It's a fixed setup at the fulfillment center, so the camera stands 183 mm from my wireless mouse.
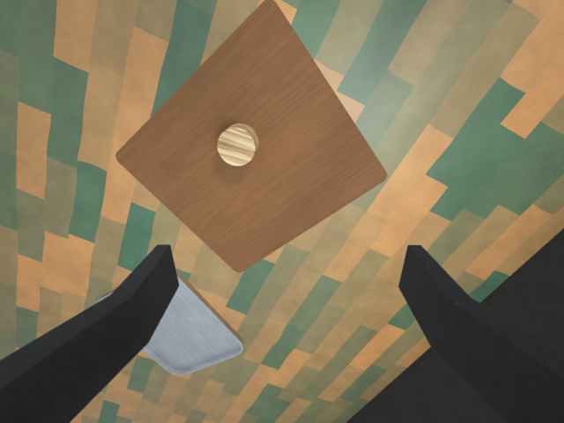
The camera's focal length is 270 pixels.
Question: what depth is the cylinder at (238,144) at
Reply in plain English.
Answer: Roughly 359 mm from the viewpoint.

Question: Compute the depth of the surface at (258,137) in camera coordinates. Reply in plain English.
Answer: It's 392 mm away.

